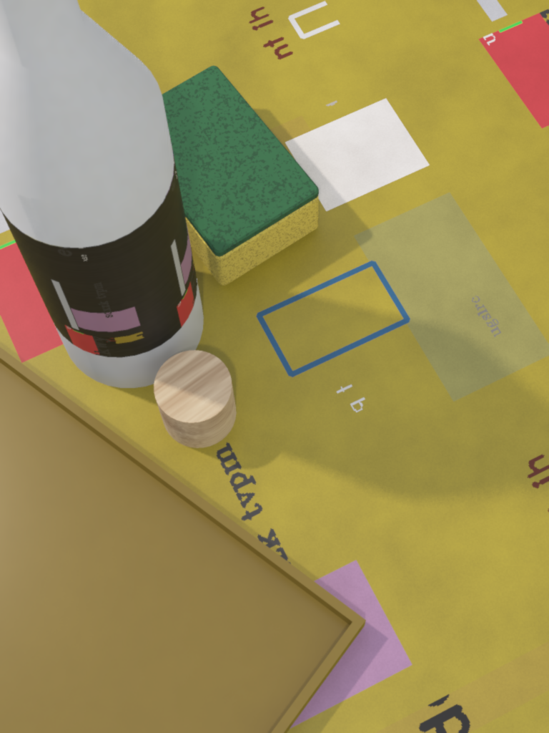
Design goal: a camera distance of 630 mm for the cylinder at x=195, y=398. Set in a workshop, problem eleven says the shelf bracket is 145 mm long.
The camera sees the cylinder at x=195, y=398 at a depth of 568 mm.
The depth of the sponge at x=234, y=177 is 613 mm.
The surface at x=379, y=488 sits 586 mm from the camera.
